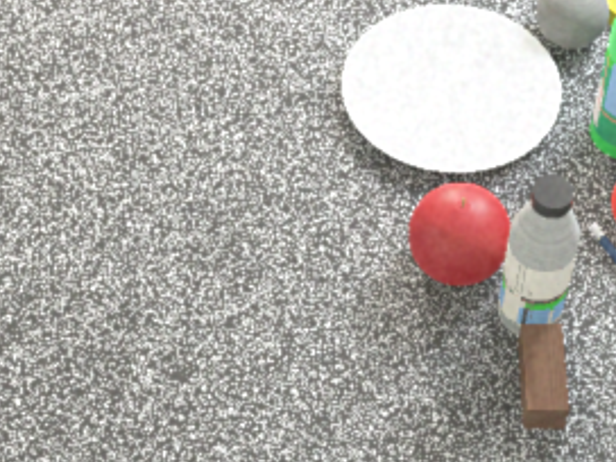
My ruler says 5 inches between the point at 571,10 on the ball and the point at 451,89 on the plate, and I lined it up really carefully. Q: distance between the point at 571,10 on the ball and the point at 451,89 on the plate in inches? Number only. 5
